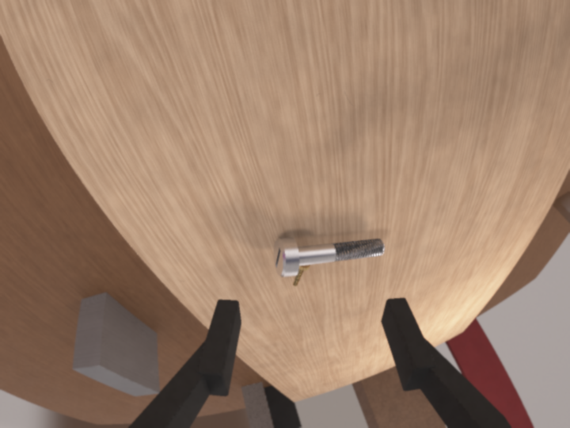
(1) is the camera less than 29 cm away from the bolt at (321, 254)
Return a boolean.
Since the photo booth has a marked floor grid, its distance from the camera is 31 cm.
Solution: False
